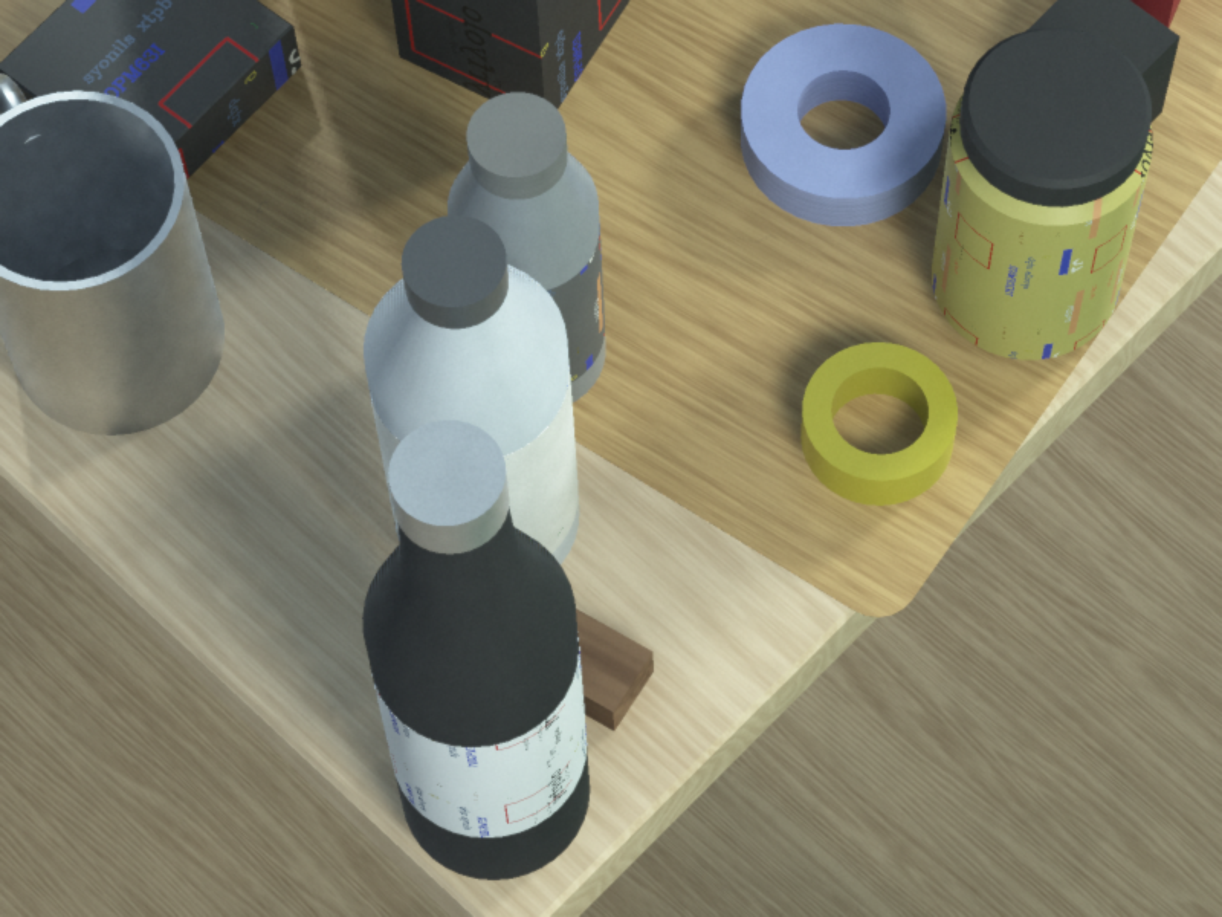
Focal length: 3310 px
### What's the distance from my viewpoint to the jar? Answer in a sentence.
Relative to the camera, the jar sits at a depth of 1.014 meters.

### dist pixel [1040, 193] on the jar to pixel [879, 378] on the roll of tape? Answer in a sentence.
The distance from pixel [1040, 193] on the jar to pixel [879, 378] on the roll of tape is 0.109 meters.

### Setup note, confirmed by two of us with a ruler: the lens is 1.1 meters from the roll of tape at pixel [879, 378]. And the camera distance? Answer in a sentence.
The z-distance from the camera to the roll of tape at pixel [879, 378] is 1.1 meters.

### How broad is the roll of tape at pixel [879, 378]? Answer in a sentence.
For the roll of tape at pixel [879, 378], the width is 0.05 meters.

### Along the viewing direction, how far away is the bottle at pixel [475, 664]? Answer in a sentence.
The bottle at pixel [475, 664] has a depth from the camera of 0.899 meters.

